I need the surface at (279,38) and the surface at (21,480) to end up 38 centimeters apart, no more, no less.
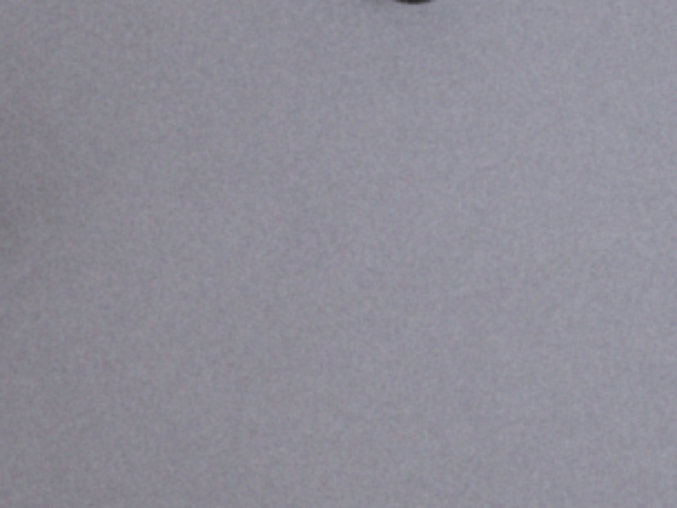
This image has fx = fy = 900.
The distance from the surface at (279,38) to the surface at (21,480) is 25.5 centimeters.
